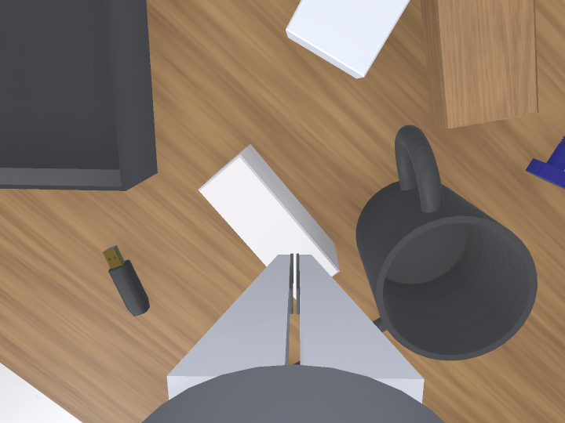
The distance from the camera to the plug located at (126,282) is 279 millimetres.
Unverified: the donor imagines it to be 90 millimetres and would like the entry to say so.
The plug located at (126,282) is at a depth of 279 millimetres.
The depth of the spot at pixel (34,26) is 251 millimetres.
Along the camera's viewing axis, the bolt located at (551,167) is 240 millimetres out.
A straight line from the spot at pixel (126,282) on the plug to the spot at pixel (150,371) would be 74 millimetres long.
